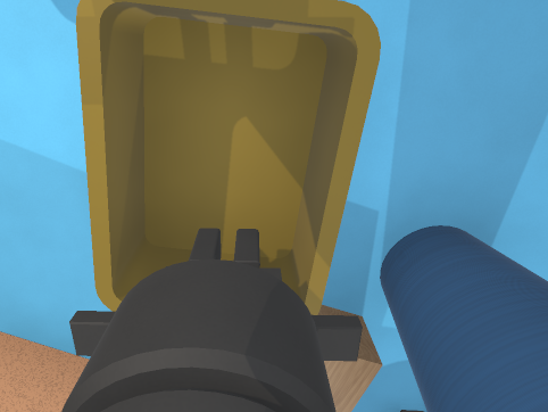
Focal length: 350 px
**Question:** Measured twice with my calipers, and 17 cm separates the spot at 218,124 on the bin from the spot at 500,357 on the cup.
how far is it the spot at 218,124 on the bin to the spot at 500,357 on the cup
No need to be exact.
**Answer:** 17 cm

